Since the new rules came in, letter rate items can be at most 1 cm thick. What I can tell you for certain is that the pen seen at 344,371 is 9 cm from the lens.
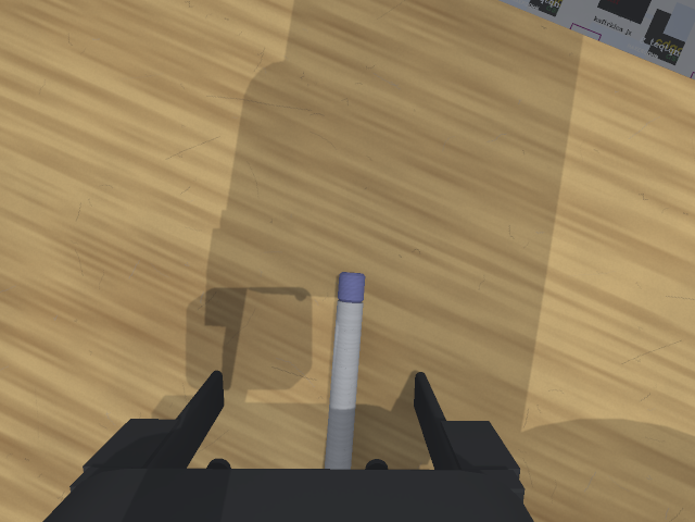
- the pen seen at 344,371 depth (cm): 9
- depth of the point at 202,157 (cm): 10
